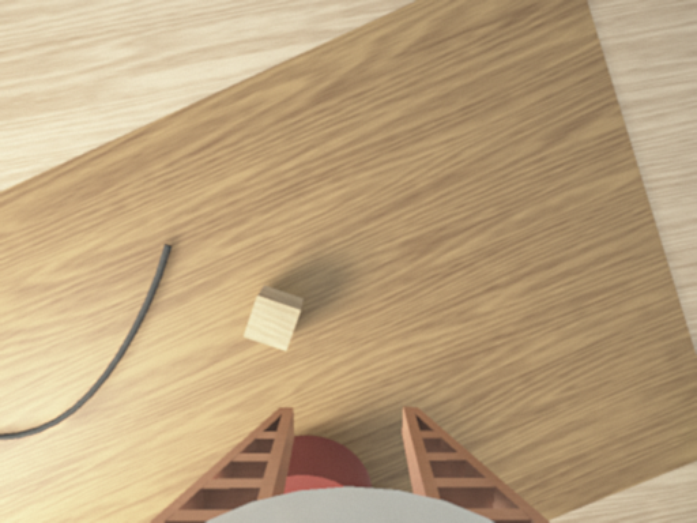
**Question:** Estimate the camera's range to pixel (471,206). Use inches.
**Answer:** The depth is 12.6 in.

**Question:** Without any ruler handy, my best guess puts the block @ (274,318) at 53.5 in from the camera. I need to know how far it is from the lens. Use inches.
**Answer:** Estimated at 11.7 in.

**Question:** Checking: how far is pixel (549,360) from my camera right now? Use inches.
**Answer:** 13.5 in, roughly.

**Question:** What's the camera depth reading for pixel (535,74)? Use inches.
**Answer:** It's about 12 in away.

